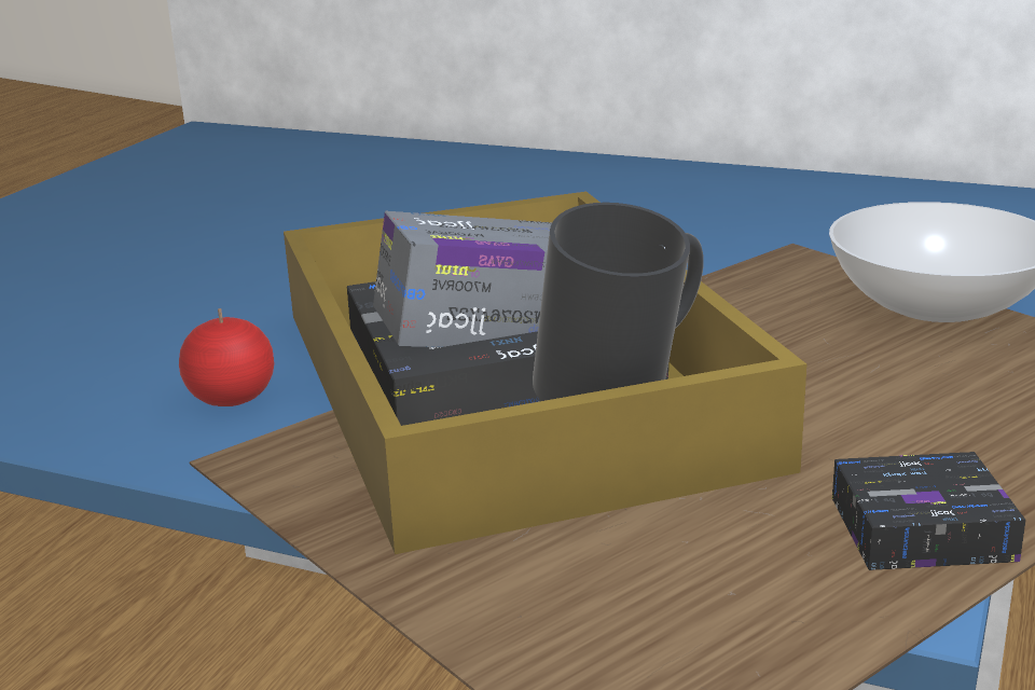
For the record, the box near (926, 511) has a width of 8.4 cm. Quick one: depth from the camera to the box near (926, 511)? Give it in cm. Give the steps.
Real span = 8.4 cm (given)
Edges: (841, 515), (1014, 506)
Span in the image = sqrt((1014 - 841)^2 + (515 - 506)^2) = 173 px
Focal length: about 1310 px
Distance = focal length * real span / span in the image = 1310 * 8.4 / 173 = 63.6 cm
